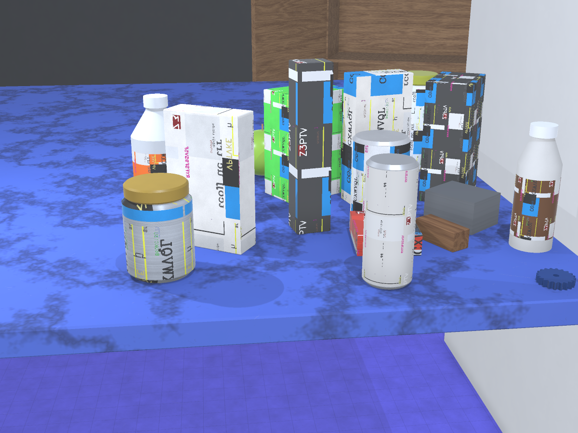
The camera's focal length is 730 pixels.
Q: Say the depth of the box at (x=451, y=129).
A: roughly 38.5 inches
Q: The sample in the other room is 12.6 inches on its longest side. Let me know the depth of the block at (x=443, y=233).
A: roughly 33.6 inches
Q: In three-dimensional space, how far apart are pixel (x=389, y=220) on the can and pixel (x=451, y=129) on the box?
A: roughly 12 inches
